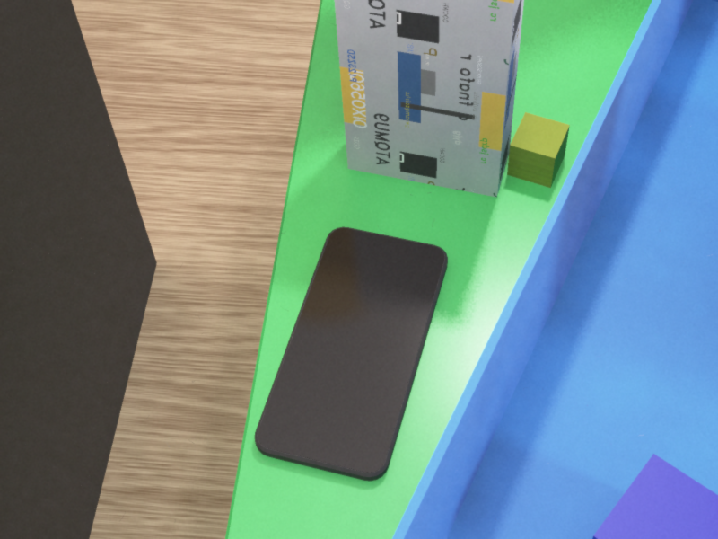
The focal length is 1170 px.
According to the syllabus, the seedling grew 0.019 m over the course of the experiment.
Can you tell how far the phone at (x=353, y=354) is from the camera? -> The camera is 0.672 m from the phone at (x=353, y=354).
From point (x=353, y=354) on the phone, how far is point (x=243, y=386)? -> Roughly 0.98 m.
